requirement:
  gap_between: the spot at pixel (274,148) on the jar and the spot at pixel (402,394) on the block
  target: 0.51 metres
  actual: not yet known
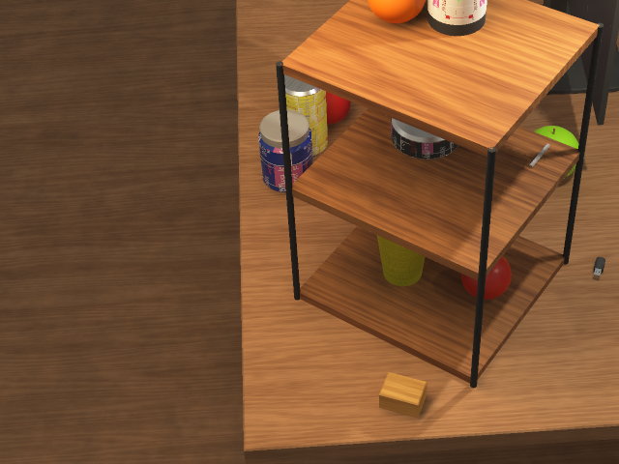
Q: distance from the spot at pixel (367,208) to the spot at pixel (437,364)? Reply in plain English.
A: A straight line from the spot at pixel (367,208) to the spot at pixel (437,364) would be 0.22 metres long.
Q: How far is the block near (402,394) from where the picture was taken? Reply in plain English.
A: The block near (402,394) has a depth from the camera of 1.5 metres.
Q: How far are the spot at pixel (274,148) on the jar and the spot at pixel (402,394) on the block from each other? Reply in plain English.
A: Measured point to point, the spot at pixel (274,148) on the jar and the spot at pixel (402,394) on the block are 0.42 metres apart.
